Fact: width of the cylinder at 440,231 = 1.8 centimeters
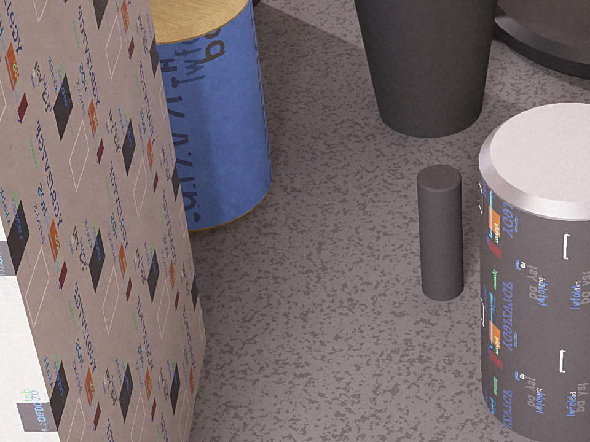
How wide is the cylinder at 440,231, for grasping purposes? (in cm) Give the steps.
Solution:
True span = 1.8 cm (given)
So the width is 1.8 cm.
